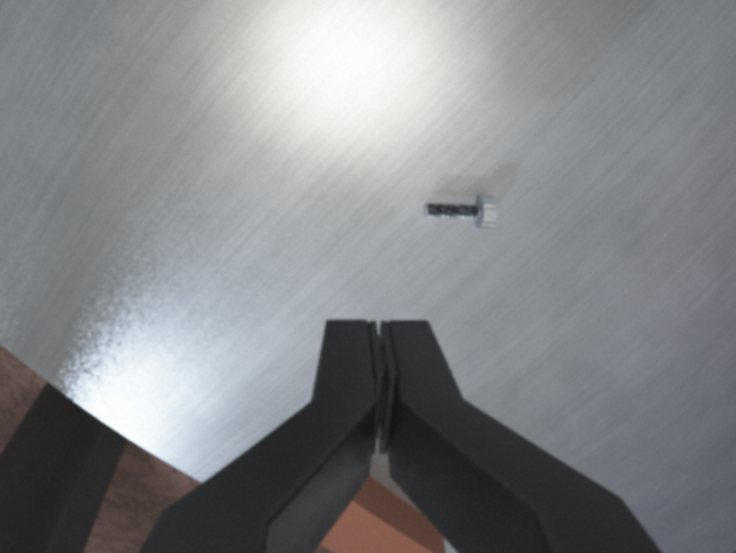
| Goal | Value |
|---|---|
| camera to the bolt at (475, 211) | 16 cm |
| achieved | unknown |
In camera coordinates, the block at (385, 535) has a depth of 18 cm.
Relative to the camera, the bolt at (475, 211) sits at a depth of 13 cm.
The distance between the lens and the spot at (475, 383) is 17 cm.
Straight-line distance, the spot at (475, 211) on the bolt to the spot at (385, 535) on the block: 14 cm.
